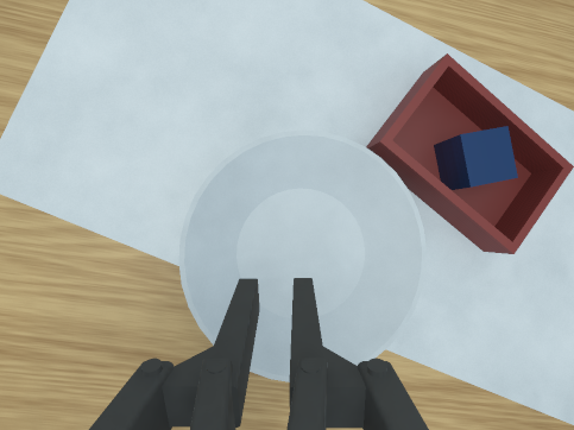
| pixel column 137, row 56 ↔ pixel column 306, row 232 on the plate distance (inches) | 6 |
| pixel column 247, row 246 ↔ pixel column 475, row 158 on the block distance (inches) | 6 |
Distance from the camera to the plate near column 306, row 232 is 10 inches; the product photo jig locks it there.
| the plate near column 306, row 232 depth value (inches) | 10 |
